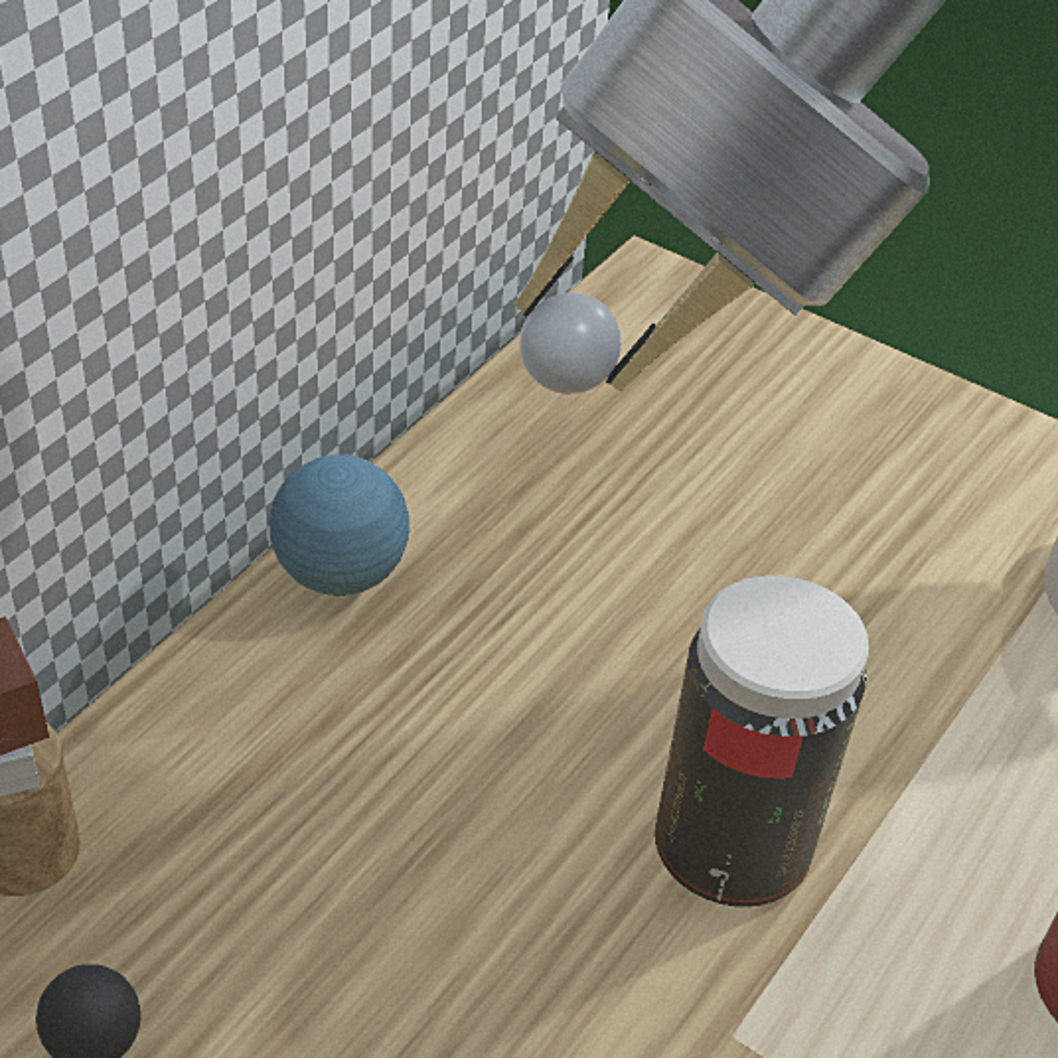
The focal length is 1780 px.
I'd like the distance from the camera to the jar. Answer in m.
Around 0.652 metres
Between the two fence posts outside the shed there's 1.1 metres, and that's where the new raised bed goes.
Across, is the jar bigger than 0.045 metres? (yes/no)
Yes
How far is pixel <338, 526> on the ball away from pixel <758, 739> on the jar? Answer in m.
Around 0.239 metres
